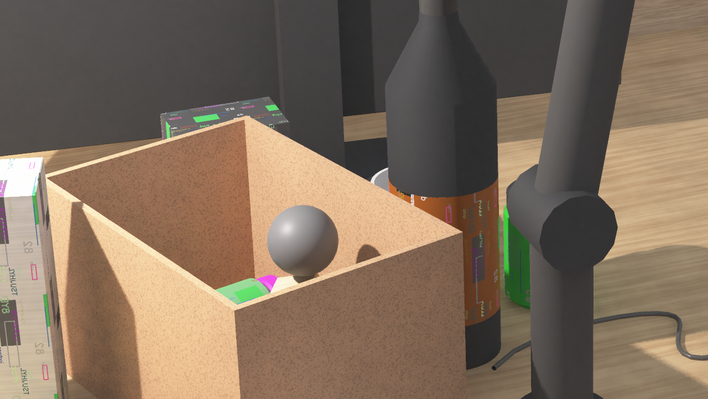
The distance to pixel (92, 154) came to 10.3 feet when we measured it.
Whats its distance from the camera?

10.3 feet

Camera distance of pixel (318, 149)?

~9.6 feet

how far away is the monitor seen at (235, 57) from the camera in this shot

~9.5 feet

